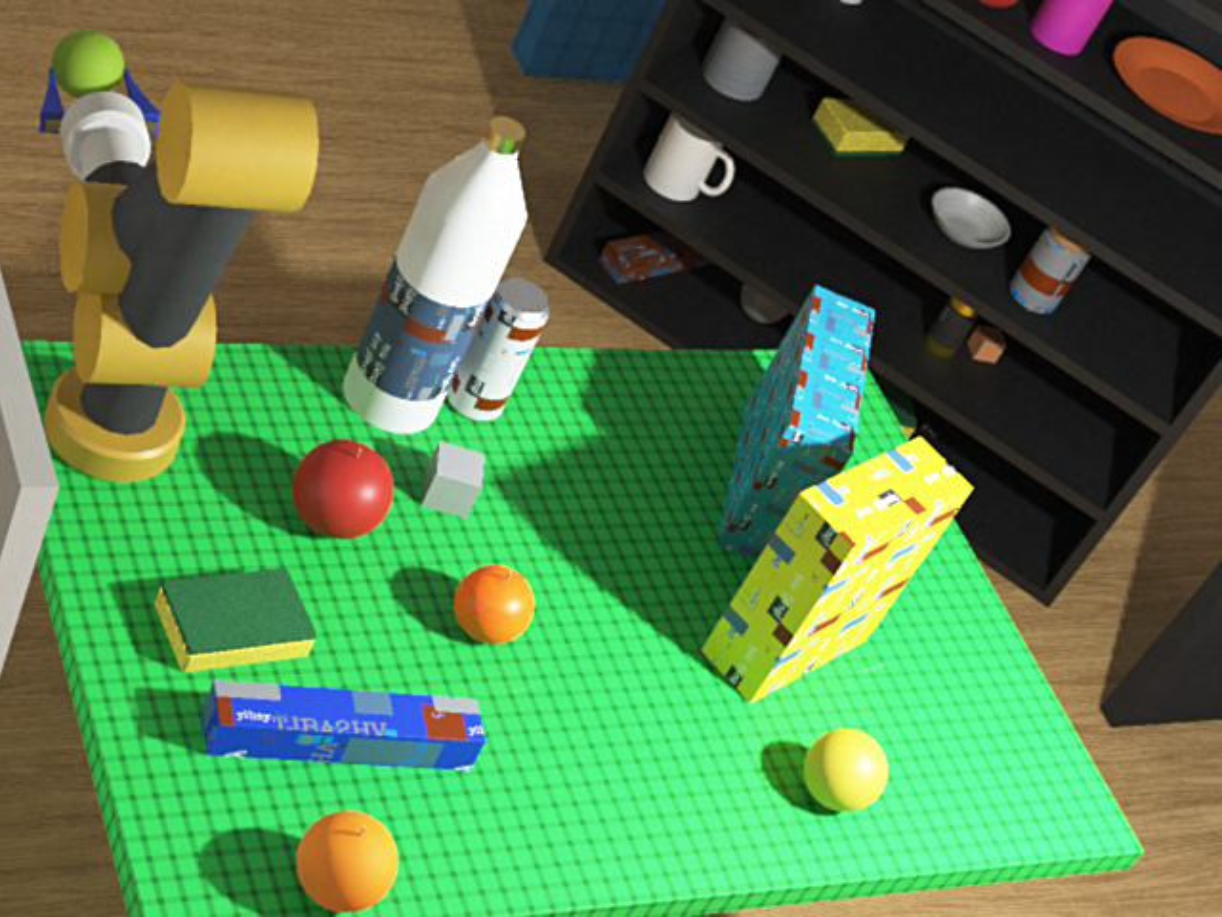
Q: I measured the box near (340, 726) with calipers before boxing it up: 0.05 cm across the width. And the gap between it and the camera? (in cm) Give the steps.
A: 0.05 cm can't be right, so I'll go by the picture.
Physical size ≈ 5.5 cm
Opposite edges: (340, 763), (344, 691)
Size in the image = √((344 − 340)² + (763 − 691)²) = 72 px
Focal length ≈ 2380 px
Distance from the camera = focal length × physical size / size in the image = 2380 × 5.5 / 72 = 181.8 cm
